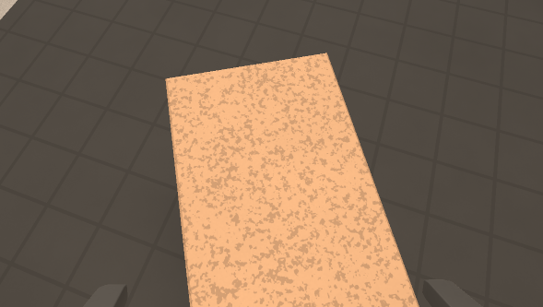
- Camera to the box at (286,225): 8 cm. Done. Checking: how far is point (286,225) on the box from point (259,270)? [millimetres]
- It comes to 11 mm.
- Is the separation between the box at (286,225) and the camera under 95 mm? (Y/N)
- Y
